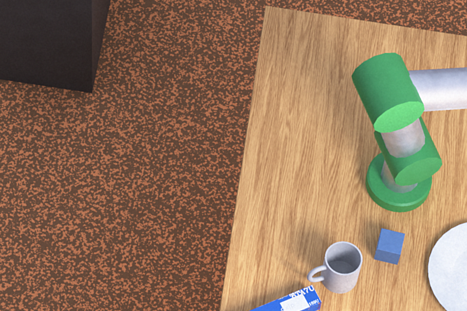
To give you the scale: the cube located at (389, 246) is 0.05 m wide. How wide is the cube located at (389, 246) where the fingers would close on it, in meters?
0.05 m

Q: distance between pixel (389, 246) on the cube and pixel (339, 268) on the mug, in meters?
0.11 m

